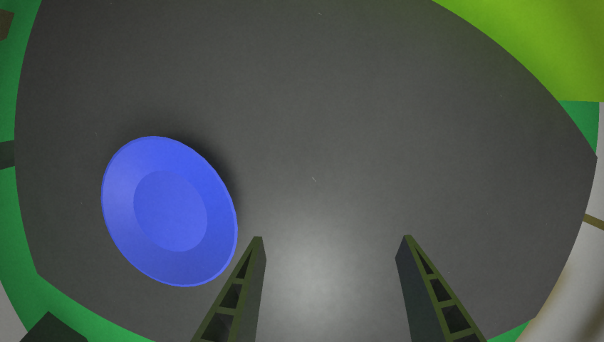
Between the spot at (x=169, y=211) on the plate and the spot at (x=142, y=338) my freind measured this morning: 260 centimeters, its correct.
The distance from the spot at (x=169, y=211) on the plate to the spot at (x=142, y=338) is 260 centimeters.
